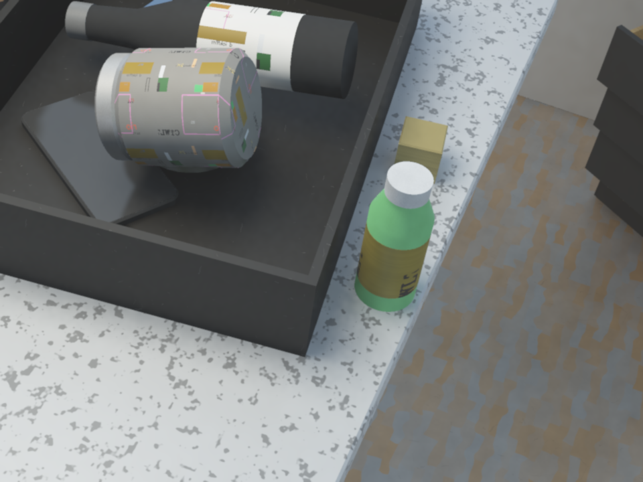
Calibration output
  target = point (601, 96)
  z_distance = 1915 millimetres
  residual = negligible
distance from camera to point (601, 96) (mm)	1915
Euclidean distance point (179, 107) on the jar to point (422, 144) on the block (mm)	170
